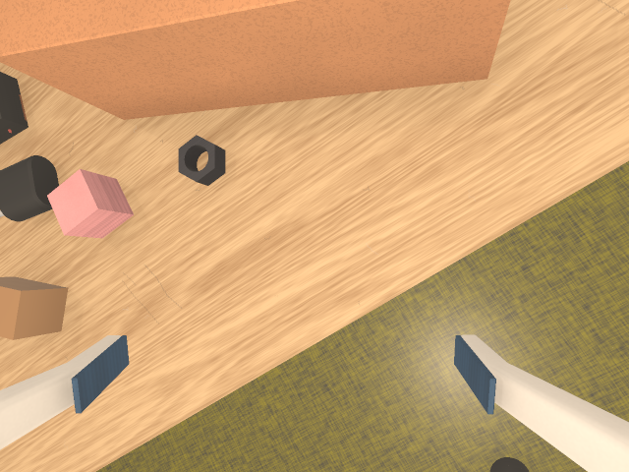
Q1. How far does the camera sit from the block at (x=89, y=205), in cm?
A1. 24.4

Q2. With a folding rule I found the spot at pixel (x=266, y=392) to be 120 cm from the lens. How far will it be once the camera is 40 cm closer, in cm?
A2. 80

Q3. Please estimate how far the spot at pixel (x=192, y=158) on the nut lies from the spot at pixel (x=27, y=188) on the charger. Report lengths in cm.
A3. 12.9

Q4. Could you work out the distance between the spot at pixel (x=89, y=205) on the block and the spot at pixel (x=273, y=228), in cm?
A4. 12.2

